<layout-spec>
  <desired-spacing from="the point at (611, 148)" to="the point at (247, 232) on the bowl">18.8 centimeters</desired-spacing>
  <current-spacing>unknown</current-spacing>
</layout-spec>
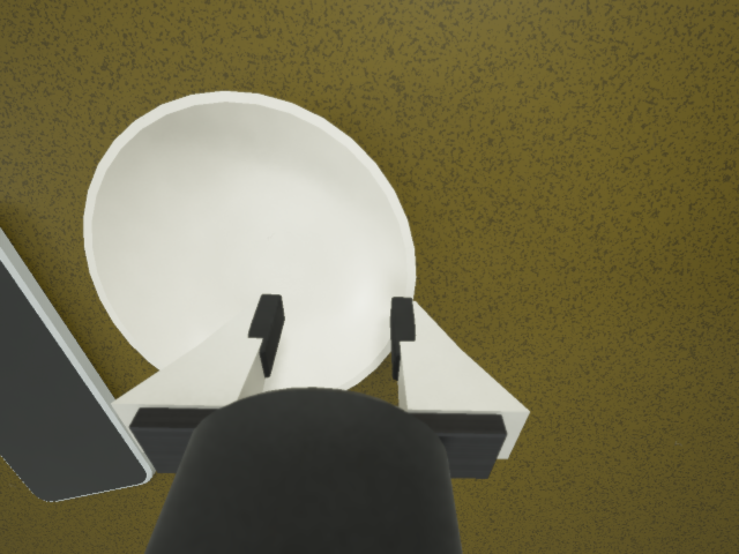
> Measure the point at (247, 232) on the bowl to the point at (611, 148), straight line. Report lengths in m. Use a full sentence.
The 3D distance between the point at (247, 232) on the bowl and the point at (611, 148) comes to 0.143 m.
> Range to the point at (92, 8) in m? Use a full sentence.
The depth of the point at (92, 8) is 0.136 m.
